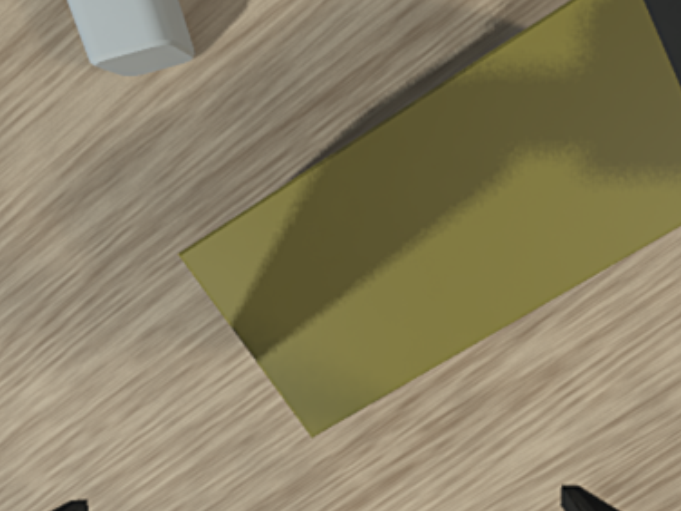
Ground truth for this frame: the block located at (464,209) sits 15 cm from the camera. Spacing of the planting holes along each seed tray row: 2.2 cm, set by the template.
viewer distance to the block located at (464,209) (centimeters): 15
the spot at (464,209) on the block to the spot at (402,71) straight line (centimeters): 9.1
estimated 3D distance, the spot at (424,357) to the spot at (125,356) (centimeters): 15
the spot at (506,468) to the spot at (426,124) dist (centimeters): 17.8
